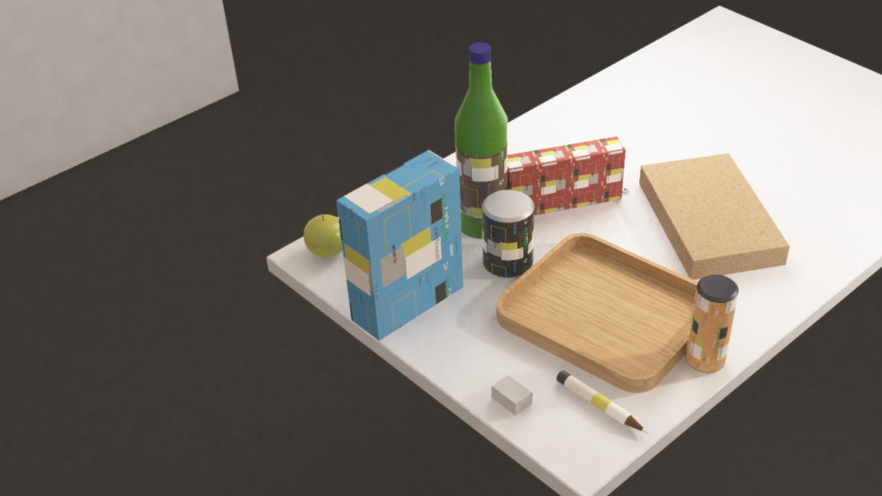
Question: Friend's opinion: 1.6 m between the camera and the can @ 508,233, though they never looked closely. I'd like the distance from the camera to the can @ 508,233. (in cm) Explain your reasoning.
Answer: True size ≈ 12.6 cm
Edge pixels: (508, 190), (508, 277)
Size in pixels = 277 - 190 = 87 px
Focal length ≈ 1150 px
Distance from the camera = focal length * true size / size in pixels = 1150 * 12.6 / 87 = 166.6 cm
